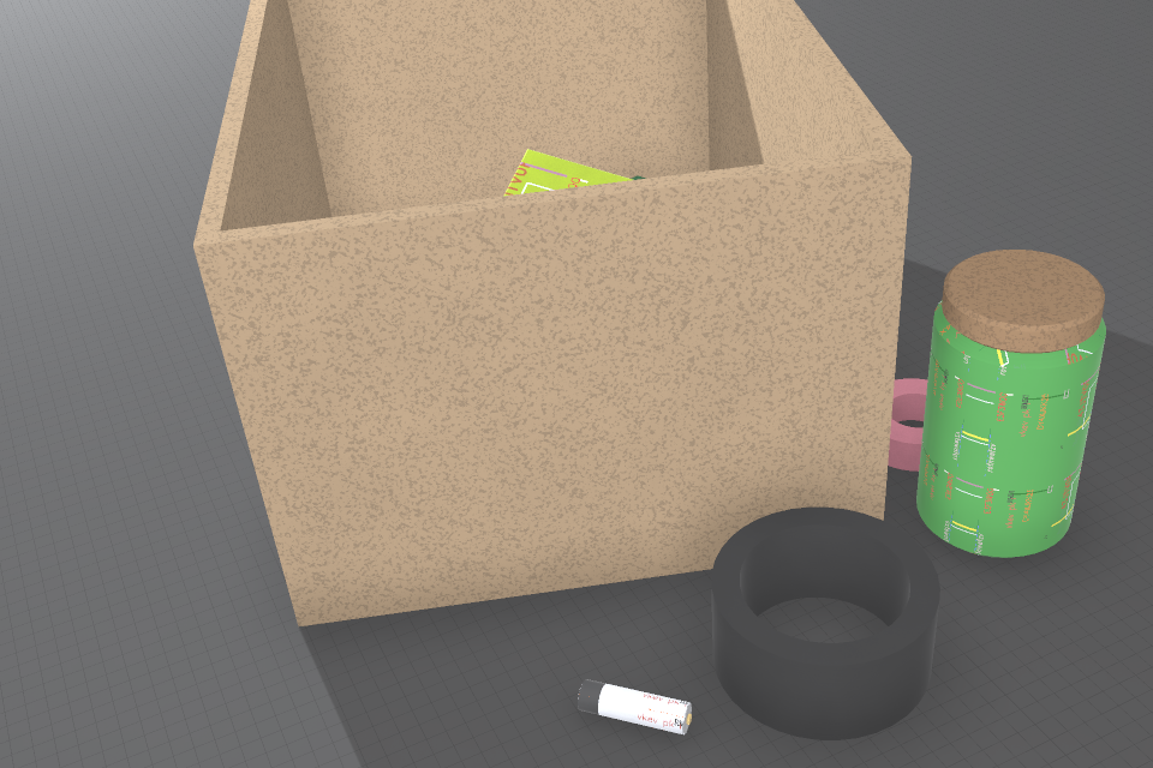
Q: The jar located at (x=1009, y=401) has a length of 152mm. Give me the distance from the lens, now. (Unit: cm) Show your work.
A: True size ≈ 15.2 cm (from the question)
Edge pixels: (978, 553), (1033, 251)
Size in the image = √((1033 − 978)² + (553 − 251)²) = 307 px
Focal length ≈ 1330 px
Depth = focal length × true size ÷ size in the image = 1330 × 15.2 ÷ 307 = 65.9 cm
